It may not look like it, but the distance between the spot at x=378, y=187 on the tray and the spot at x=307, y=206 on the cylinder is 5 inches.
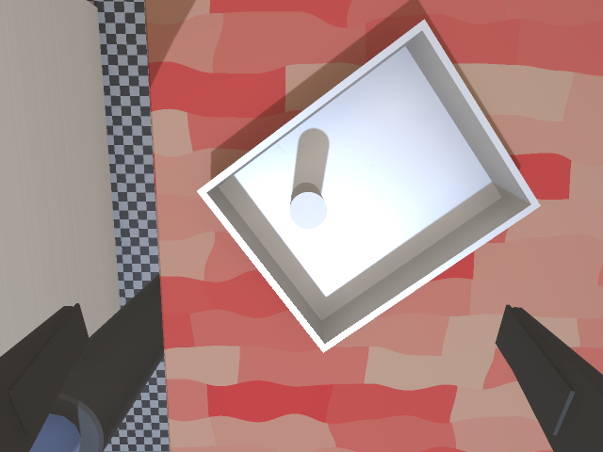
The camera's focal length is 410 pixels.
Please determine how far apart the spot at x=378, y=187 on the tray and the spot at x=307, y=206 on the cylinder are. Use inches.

Using the given value, 5 inches.

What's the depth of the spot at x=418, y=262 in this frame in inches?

18 inches from the camera.

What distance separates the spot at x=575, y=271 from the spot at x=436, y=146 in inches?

It comes to 9 inches.

